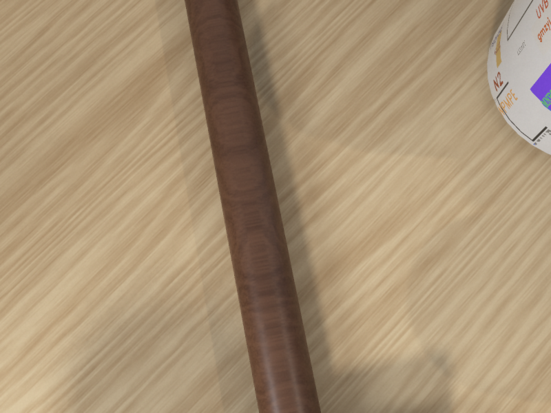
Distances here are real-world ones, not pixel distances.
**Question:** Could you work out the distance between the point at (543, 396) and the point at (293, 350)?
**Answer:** about 0.11 metres

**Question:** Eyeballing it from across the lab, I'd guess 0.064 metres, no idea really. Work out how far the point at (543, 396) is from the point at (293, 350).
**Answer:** about 0.11 metres

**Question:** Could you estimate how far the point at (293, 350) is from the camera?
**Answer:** about 0.273 metres

